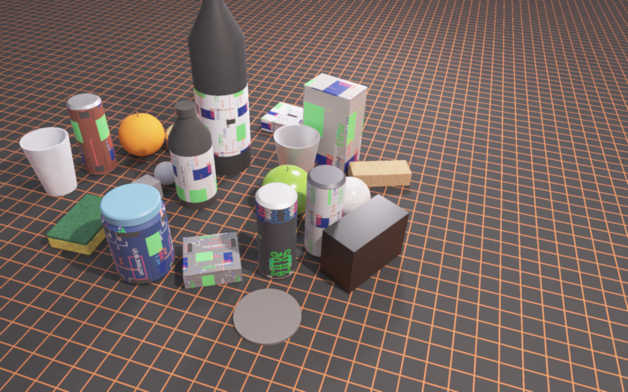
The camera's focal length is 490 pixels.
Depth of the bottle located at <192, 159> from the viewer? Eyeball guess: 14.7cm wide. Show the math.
Physical size ≈ 6.2 cm
Edge pixels: (171, 158), (212, 151)
Apparent size = √((212 - 171)² + (158 - 151)²) = 42 px
Depth = focal length × physical size / apparent size = 490 × 6.2 / 42 = 72.3 cm
